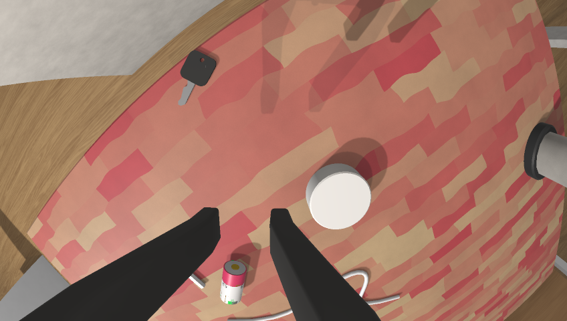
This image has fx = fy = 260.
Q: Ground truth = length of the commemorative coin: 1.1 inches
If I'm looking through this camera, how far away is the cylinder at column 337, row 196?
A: 9.3 inches
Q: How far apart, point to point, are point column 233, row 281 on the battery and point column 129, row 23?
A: 26.8 inches
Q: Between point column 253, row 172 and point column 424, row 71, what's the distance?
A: 8 inches
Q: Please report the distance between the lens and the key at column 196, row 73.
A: 8.4 inches
